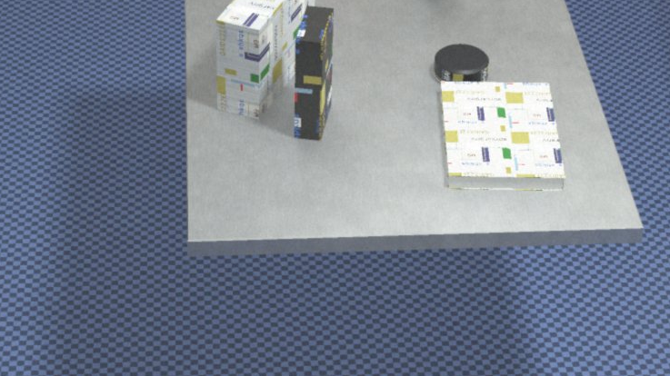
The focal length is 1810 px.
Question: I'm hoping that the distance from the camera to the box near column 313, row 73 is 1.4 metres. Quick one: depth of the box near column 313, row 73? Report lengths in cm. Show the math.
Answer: Real size ~ 19.6 cm
Endpoints: (311, 139), (314, 6)
Apparent size = sqrt((314 - 311)**2 + (139 - 6)**2) = 133 px
Depth = focal length * real size / apparent size = 1810 * 19.6 / 133 = 266.7 cm
